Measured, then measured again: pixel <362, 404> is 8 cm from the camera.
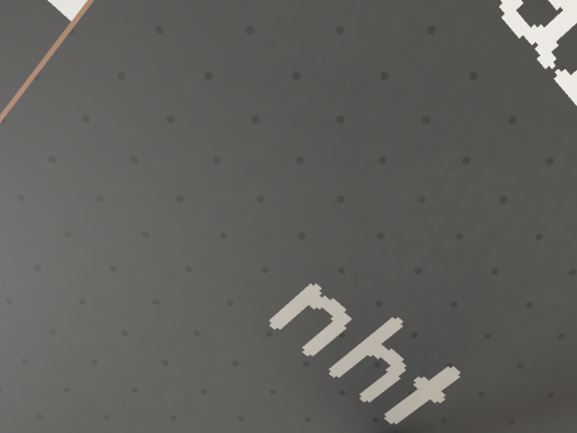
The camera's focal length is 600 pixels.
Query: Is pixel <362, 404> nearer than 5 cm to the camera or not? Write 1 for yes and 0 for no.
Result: 0
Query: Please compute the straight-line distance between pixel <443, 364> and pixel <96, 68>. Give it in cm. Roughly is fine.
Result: 5 cm
